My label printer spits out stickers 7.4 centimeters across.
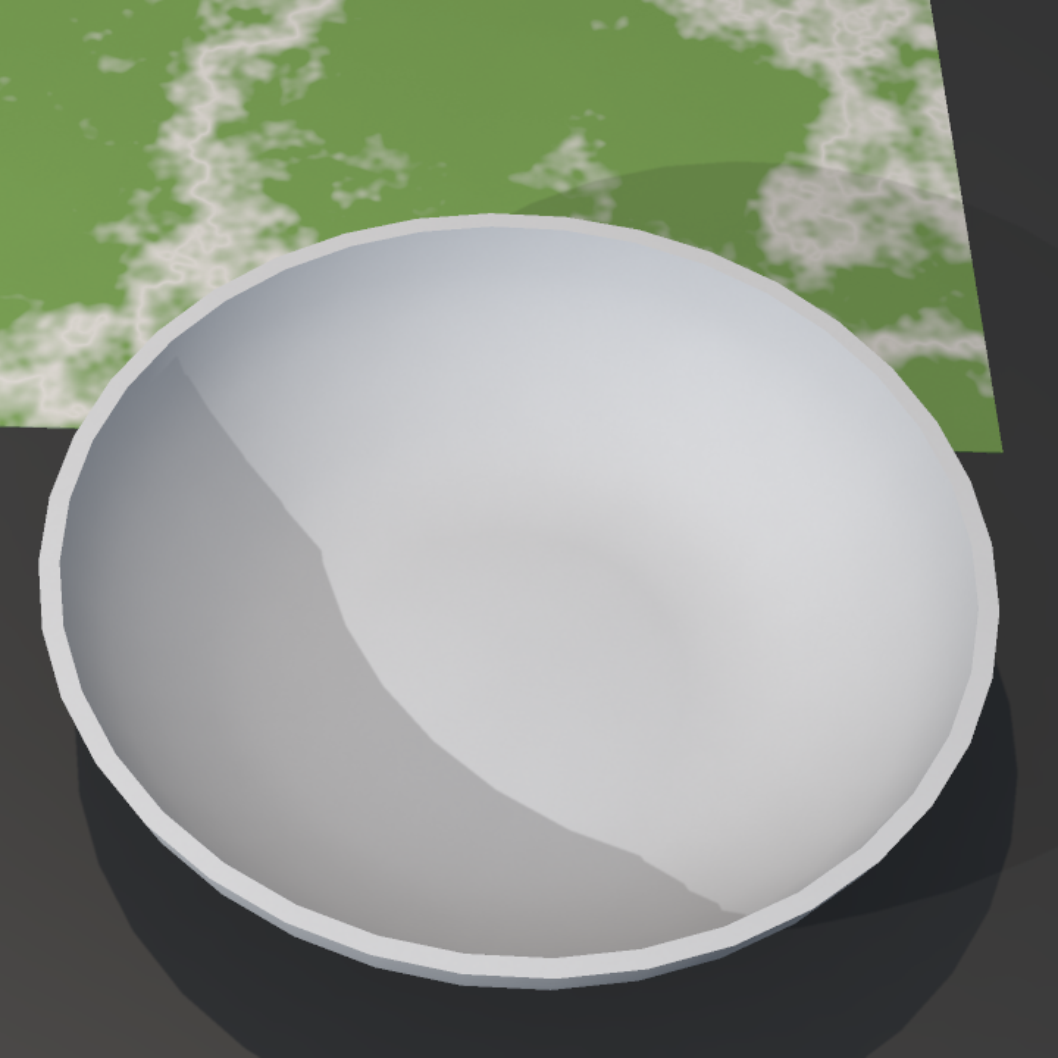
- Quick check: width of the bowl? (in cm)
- 13.7 centimeters.
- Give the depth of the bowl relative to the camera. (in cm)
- 41.6 centimeters.
